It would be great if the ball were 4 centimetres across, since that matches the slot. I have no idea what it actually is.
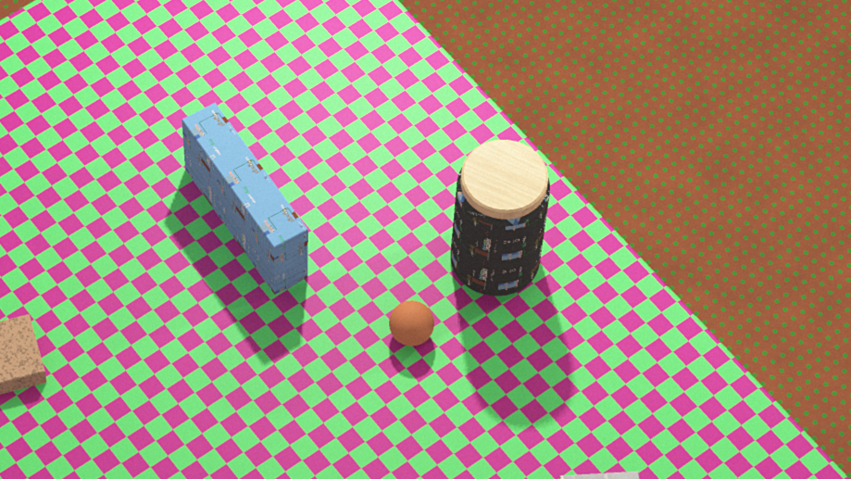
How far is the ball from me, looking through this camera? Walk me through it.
True span ~ 4.2 cm
Opposite edges: (389, 322), (433, 322)
Span in pixels = 433 - 389 = 44 px
Focal length ~ 2640 px
Depth = focal length * true span / span in pixels = 2640 * 4.2 / 44 = 252.0 cm
